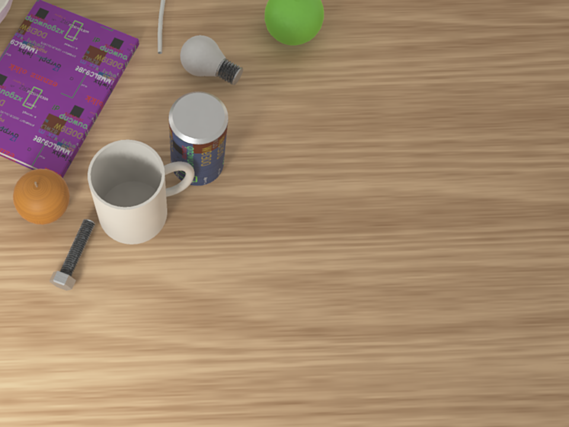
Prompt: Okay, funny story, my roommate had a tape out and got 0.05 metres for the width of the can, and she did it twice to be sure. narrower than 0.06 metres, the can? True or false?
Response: True

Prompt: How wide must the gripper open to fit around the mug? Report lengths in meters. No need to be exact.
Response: 0.08 metres

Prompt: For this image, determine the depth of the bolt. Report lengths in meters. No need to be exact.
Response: 0.73 metres

